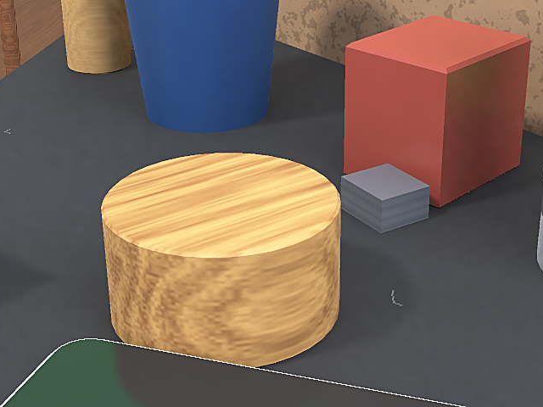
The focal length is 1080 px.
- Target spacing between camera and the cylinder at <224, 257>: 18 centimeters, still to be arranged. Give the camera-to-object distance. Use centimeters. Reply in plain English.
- Maybe 24.8 cm.
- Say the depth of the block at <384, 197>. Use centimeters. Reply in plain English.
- The camera is 32.6 cm from the block at <384, 197>.
